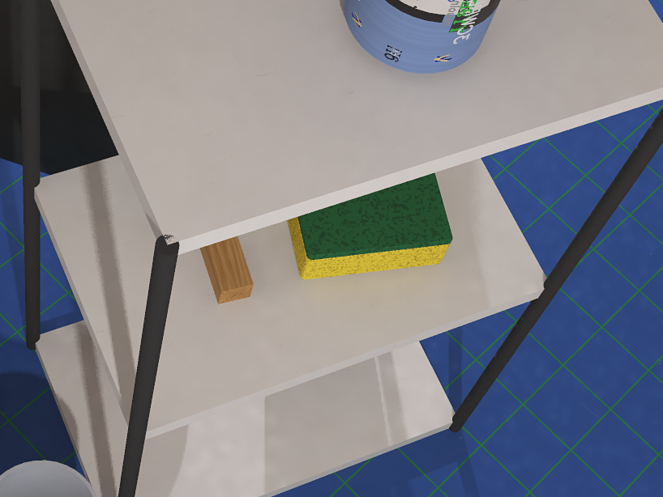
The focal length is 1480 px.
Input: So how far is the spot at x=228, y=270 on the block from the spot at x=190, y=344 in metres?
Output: ~0.055m
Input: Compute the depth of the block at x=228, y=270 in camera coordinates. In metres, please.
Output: ~0.995m
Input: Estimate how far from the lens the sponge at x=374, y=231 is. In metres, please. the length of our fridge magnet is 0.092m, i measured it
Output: ~1.008m
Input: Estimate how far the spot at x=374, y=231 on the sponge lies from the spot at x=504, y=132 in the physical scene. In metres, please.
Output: ~0.238m
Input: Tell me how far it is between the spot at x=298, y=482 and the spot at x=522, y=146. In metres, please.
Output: ~0.422m
